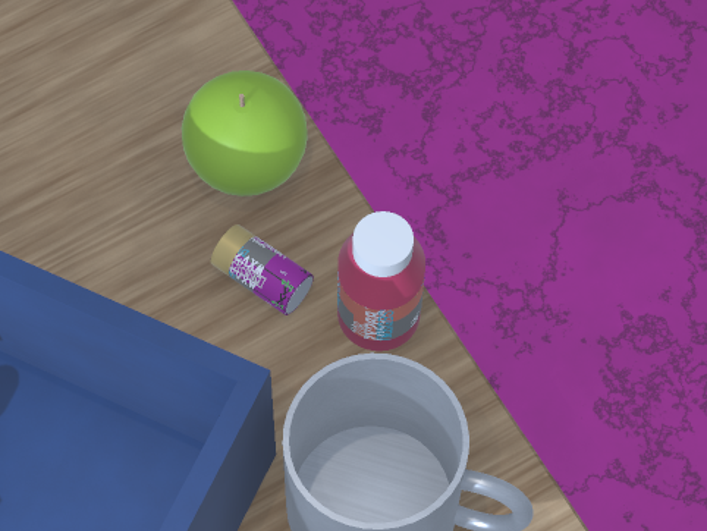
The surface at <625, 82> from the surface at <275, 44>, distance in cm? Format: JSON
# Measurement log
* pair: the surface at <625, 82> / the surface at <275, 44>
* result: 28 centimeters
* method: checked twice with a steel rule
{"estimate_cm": 28}
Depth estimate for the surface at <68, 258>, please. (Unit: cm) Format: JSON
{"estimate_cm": 93.2}
